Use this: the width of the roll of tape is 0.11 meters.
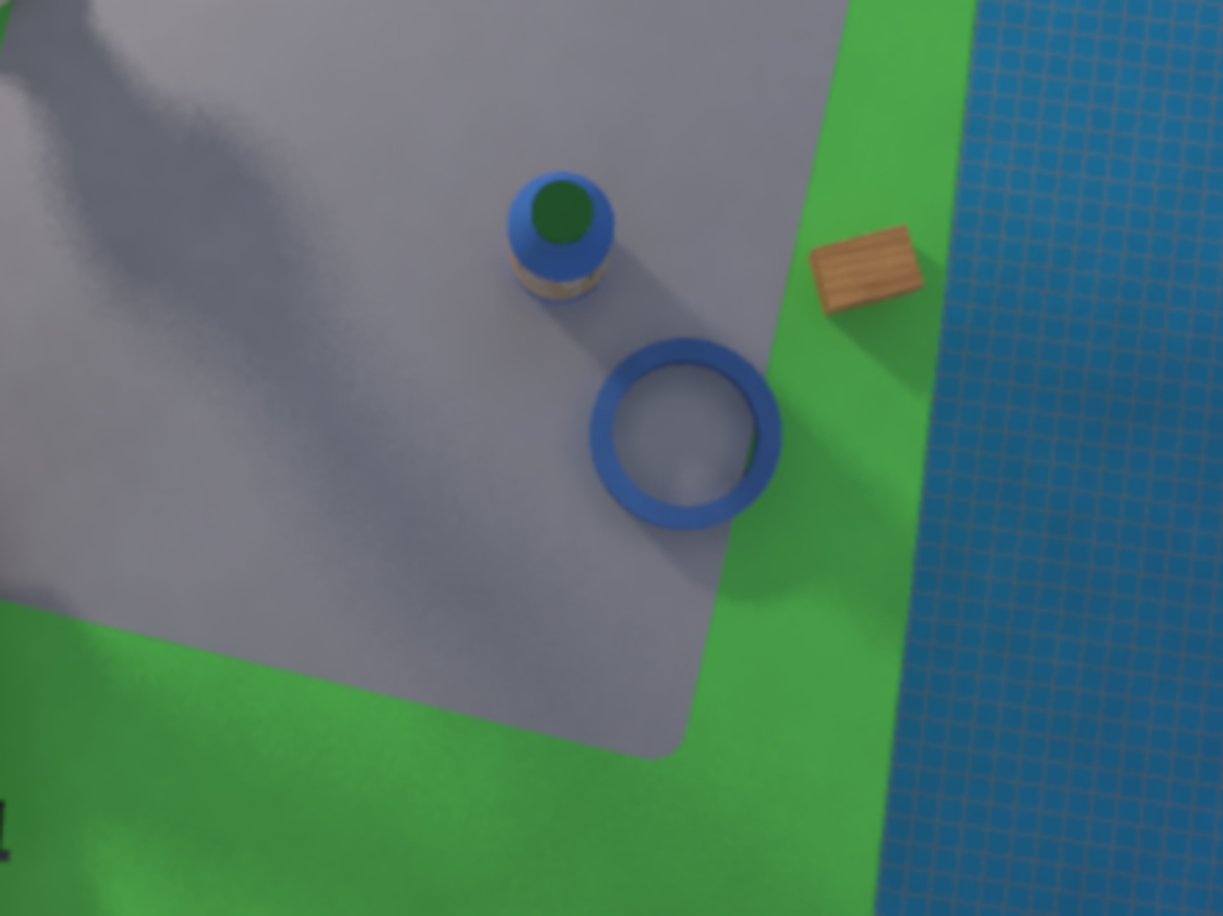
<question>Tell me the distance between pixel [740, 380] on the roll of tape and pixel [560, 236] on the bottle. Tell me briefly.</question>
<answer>Straight line: 0.19 meters.</answer>
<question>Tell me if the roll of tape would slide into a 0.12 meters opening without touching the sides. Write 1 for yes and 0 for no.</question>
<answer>1</answer>
